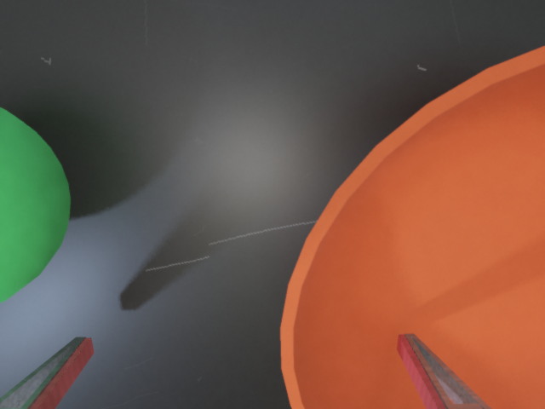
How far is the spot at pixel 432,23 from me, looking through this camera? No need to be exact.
9 cm
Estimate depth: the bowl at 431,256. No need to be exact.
11 cm
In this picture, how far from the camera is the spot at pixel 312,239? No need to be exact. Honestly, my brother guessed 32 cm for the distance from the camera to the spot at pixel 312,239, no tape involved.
7 cm
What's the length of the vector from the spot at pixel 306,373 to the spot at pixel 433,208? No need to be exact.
6 cm
